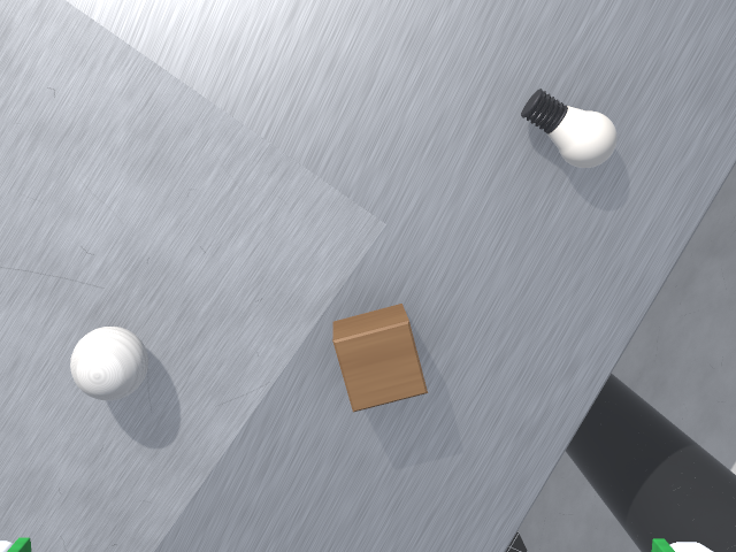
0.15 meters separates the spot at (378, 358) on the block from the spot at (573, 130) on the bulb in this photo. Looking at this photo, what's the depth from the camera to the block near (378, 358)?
Roughly 0.336 meters

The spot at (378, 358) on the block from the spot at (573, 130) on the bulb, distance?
0.15 meters

